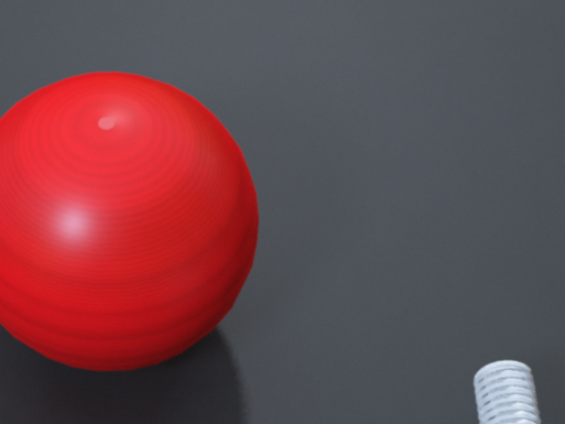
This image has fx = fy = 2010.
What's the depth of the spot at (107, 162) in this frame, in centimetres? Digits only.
25
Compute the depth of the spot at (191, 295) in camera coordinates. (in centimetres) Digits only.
25.5
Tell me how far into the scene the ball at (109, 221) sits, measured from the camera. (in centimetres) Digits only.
24.8
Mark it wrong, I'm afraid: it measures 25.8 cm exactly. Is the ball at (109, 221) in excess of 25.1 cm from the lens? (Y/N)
Y
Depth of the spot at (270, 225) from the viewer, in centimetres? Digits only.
30.6
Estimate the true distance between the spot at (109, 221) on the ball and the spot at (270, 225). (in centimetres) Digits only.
5.2
